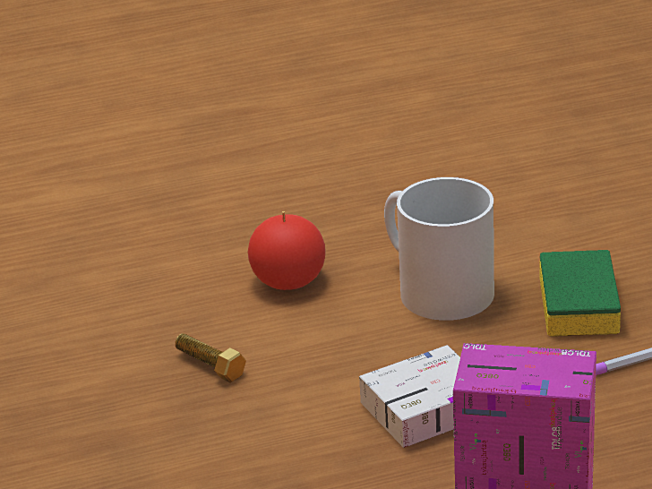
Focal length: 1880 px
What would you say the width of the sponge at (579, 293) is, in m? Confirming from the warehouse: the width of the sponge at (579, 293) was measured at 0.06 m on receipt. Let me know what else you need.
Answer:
0.06 m
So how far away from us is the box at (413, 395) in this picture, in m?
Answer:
Depth: 1.41 m.
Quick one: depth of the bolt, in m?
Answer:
Depth: 1.49 m.
